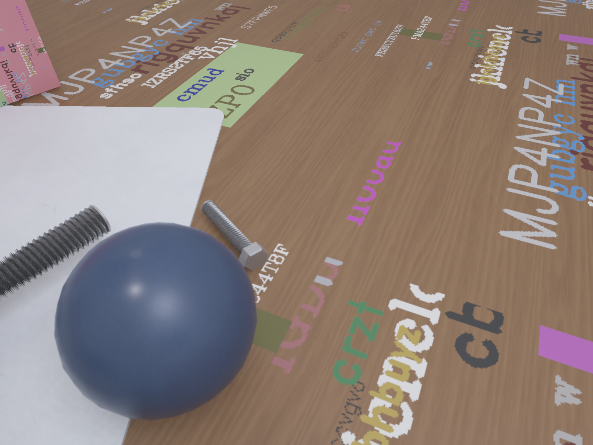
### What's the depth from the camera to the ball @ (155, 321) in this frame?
12.5 centimetres.

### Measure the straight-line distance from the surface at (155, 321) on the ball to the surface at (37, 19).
Close to 47.1 centimetres.

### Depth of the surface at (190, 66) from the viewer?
I'd estimate 37.7 centimetres.

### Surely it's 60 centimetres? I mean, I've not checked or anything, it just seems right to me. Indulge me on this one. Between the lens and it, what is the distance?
I'd estimate 37.7 centimetres.

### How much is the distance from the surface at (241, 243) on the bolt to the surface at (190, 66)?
22.4 centimetres

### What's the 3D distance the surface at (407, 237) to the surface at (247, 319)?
Close to 11.5 centimetres.

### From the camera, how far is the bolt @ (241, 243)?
The bolt @ (241, 243) sits about 21.7 centimetres away.

